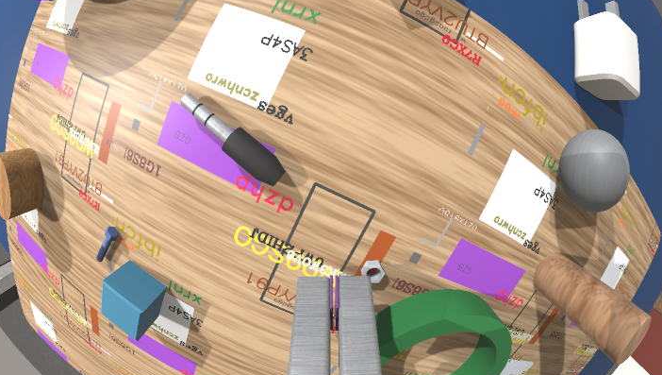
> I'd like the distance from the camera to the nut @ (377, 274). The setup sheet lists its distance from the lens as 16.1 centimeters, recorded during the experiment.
16.1 centimeters, going by the figure you gave.
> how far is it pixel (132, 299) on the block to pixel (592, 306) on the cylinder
I get 29.3 centimeters.
